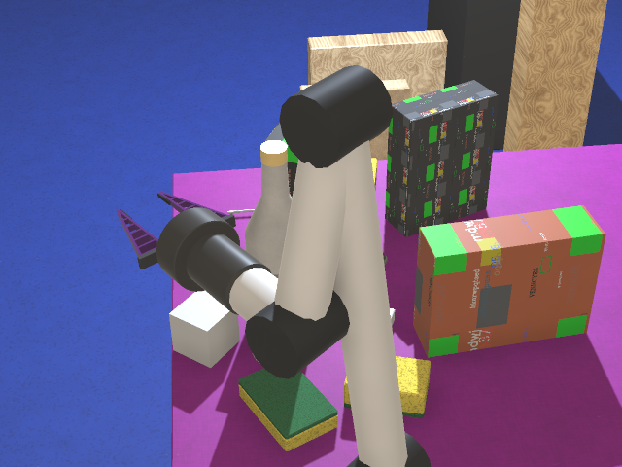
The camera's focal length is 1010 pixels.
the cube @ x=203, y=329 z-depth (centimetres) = 123.5
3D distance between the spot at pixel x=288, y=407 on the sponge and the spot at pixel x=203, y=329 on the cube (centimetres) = 14.9
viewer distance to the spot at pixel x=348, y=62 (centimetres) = 340.9
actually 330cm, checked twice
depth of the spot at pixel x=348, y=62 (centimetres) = 330
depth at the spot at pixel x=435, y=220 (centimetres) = 145.5
